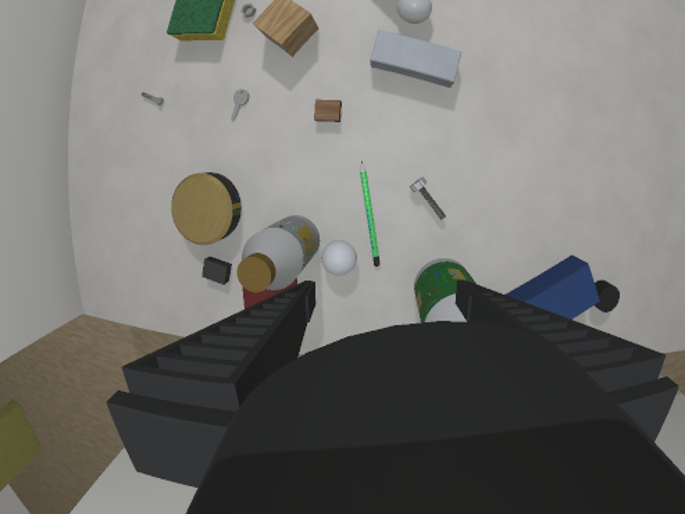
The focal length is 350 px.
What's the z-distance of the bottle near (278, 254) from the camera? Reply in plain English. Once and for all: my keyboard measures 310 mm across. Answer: The depth is 298 mm.
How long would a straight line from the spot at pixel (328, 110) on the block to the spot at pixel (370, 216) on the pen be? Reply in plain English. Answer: My estimate is 126 mm.
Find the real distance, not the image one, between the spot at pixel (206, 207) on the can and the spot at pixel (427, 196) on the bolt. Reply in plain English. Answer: ~249 mm
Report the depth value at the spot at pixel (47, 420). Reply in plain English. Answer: 1616 mm or so.
